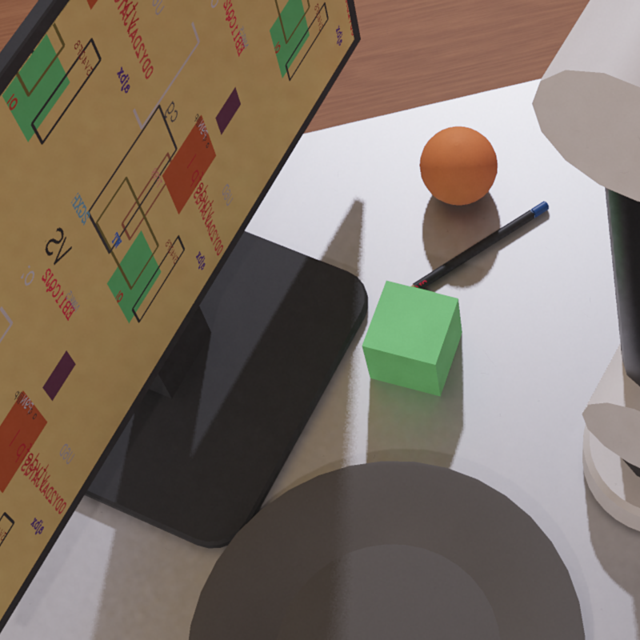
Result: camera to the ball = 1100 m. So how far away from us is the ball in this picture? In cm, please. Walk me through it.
1100 m can't be right, so I'll go by the picture.
True size ≈ 5.5 cm
Edges: (419, 165), (497, 165)
Apparent size = 497 − 419 = 78 px
Focal length ≈ 1490 px
Depth = focal length × true size / apparent size = 1490 × 5.5 / 78 = 105.1 cm
